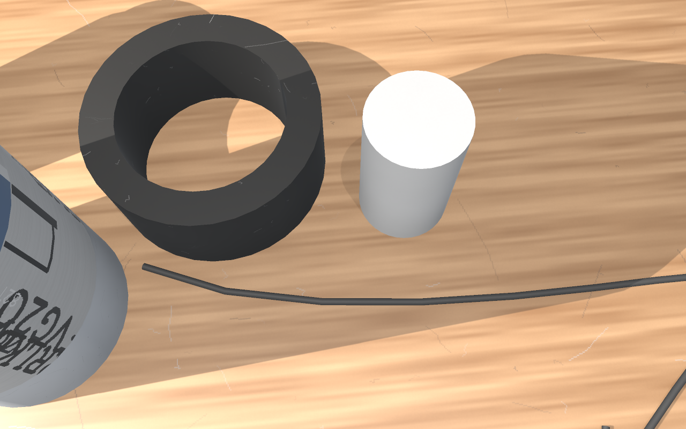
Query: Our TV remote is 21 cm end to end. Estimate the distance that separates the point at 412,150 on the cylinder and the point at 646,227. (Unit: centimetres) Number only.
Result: 14.3
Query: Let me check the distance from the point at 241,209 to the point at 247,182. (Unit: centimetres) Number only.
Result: 1.3
